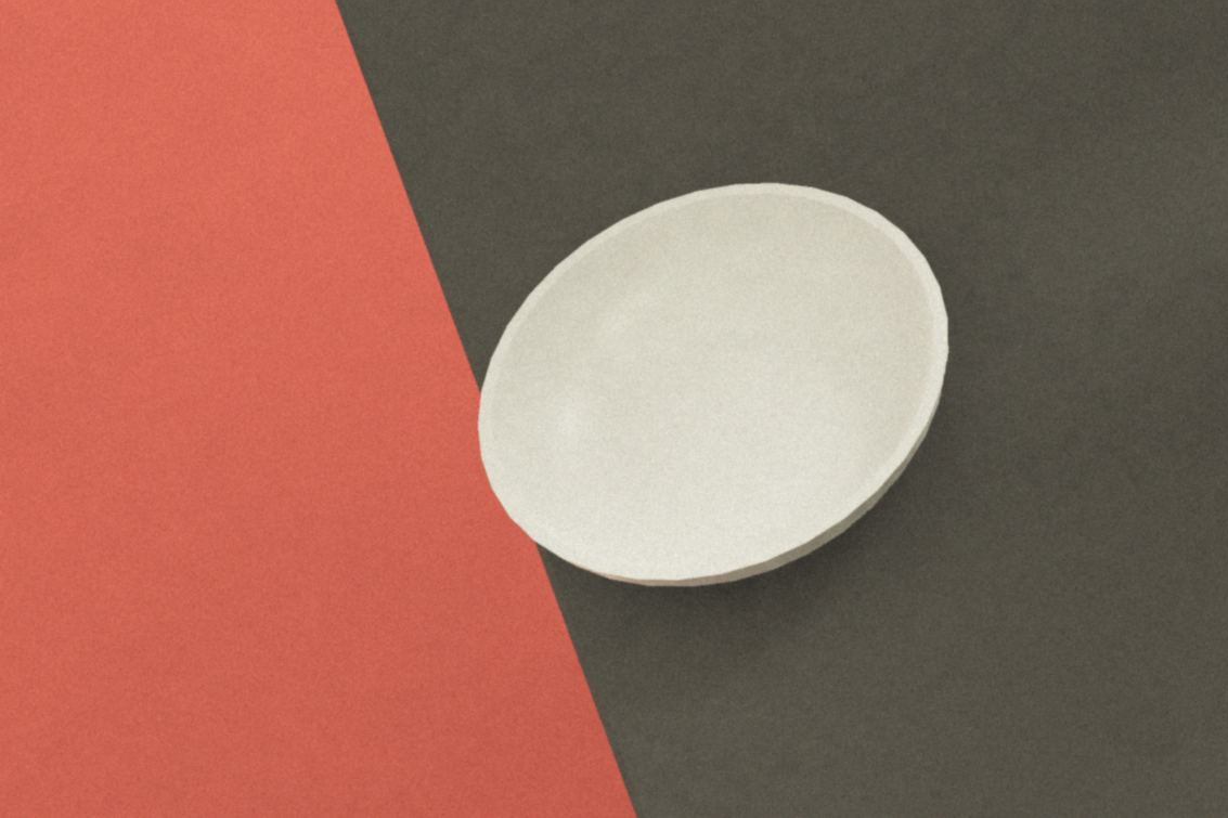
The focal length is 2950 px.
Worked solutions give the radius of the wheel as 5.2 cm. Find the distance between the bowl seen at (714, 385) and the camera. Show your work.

True size ≈ 10.9 cm
Edge pixels: (492, 487), (938, 286)
Size in pixels = √((938 − 492)² + (487 − 286)²) = 489 px
Distance from the camera = focal length × true size / size in pixels = 2950 × 10.9 / 489 = 65.8 cm
